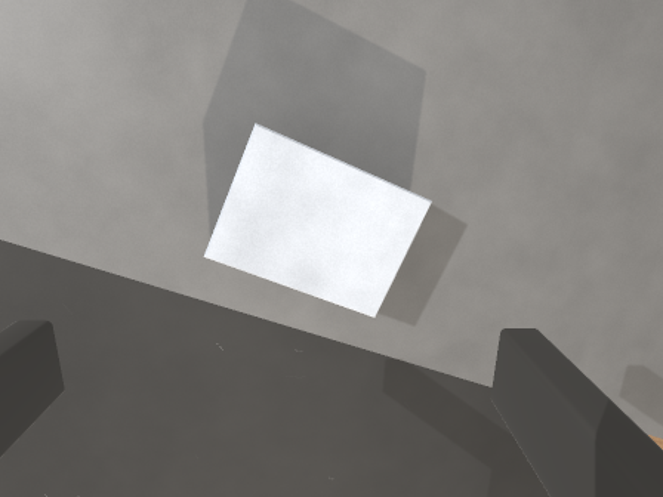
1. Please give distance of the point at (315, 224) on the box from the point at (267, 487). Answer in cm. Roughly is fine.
Measured point to point, the point at (315, 224) on the box and the point at (267, 487) are 17 centimetres apart.
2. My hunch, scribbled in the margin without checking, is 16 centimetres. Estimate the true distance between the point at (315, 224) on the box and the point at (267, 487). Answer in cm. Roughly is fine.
As the crow flies, the point at (315, 224) on the box to the point at (267, 487) is 17 centimetres.
